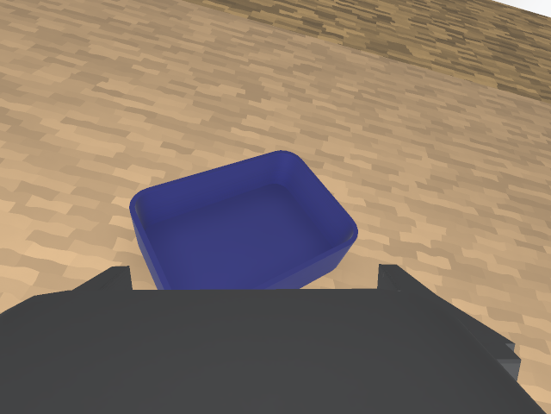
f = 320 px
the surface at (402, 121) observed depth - 24.4 inches
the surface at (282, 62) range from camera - 26.3 inches
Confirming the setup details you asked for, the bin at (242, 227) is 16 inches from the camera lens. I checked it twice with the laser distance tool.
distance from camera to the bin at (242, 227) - 16 inches
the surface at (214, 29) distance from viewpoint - 28.4 inches
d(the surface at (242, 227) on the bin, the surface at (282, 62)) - 17.3 inches
